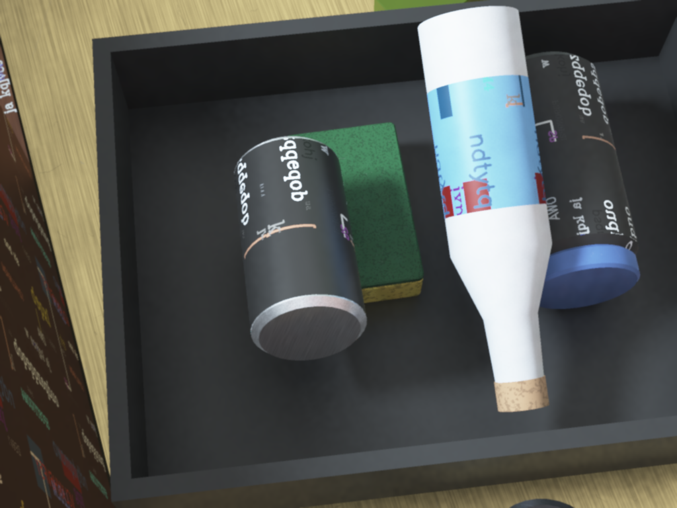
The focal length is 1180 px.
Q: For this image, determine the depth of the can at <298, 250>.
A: 658 millimetres
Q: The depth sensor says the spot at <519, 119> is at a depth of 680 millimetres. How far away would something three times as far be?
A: 2040 millimetres
